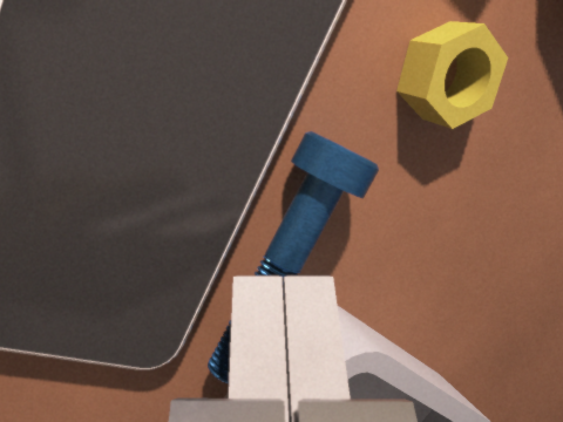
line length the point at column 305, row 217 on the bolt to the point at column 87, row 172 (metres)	0.058
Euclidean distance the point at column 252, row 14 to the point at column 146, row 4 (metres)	0.025
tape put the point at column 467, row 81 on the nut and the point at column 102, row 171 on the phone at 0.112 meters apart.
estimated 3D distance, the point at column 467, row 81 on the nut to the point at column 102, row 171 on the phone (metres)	0.112
